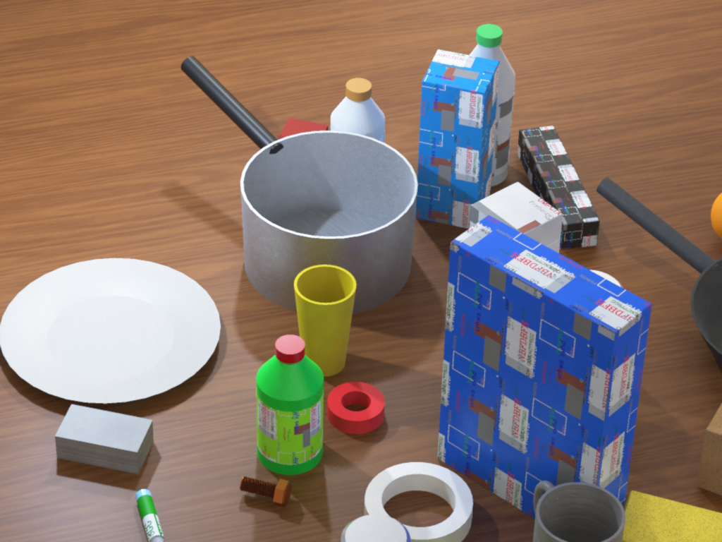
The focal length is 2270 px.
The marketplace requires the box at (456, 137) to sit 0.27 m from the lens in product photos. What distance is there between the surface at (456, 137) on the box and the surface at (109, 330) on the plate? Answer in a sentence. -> The 3D distance between the surface at (456, 137) on the box and the surface at (109, 330) on the plate comes to 0.46 m.
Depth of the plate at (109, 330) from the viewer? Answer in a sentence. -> The depth at the plate at (109, 330) is 2.53 m.
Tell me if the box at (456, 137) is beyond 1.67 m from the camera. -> yes
